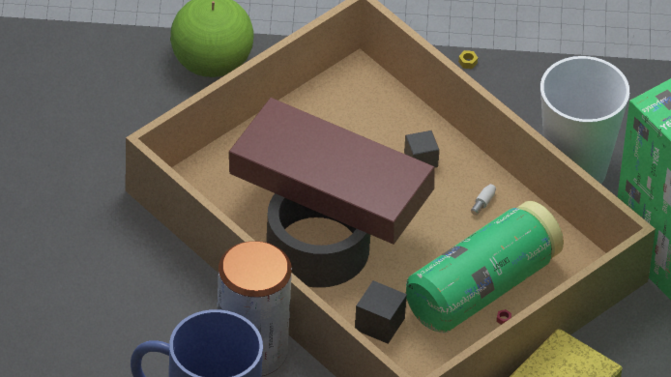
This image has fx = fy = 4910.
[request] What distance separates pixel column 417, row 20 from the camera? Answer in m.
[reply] 5.75 m
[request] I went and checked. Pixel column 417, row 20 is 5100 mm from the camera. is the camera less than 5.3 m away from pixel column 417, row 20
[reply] Yes
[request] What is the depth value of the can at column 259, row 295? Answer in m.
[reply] 3.9 m
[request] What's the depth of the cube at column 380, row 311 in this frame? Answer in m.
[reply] 3.99 m
